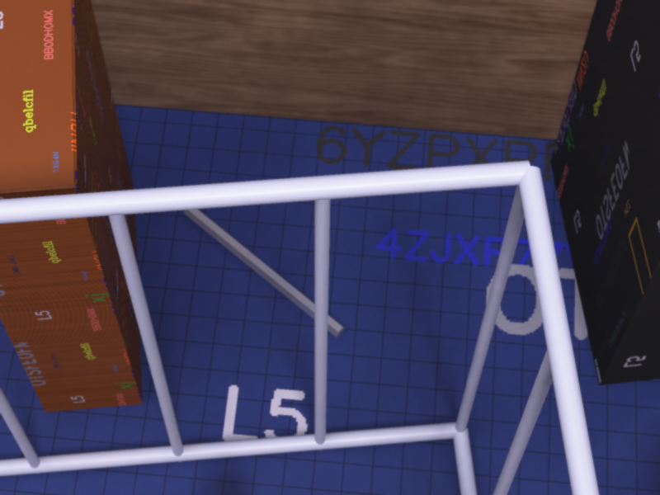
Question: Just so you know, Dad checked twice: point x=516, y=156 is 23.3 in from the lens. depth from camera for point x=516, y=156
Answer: 23.3 in

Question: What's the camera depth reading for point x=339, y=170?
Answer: 23.1 in

